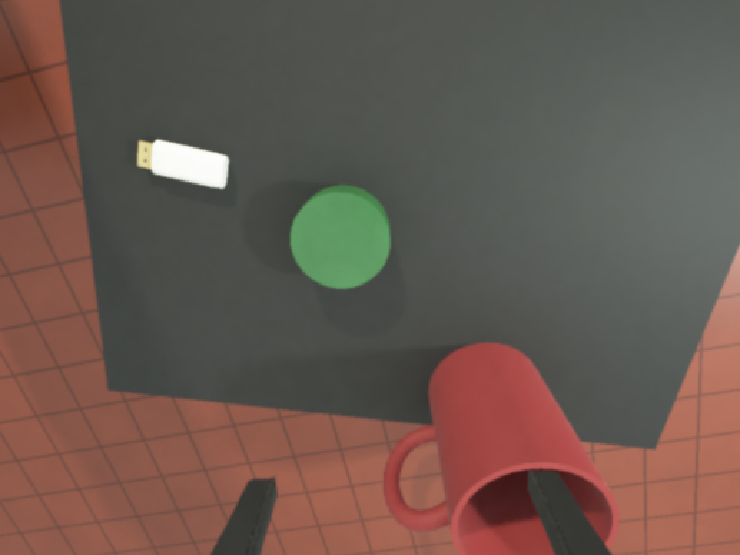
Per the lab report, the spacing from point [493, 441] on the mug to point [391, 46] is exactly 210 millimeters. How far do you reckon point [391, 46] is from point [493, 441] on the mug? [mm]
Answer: 210 millimeters
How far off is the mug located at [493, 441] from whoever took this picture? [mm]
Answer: 206 millimeters
